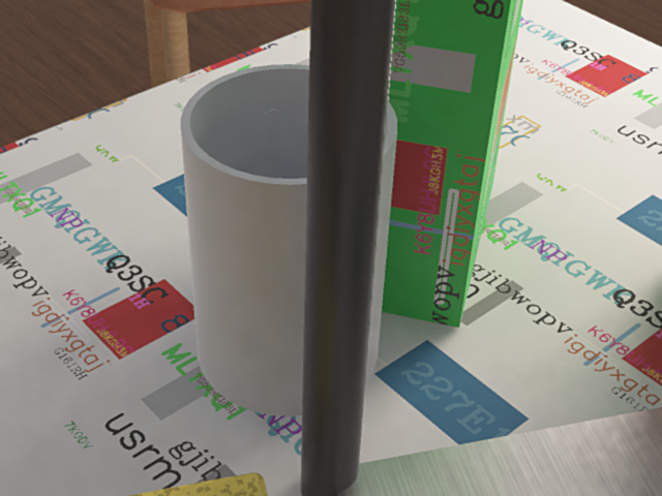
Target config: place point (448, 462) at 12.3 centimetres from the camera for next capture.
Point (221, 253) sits 34.4 centimetres from the camera.
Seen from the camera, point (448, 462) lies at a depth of 35.9 centimetres.
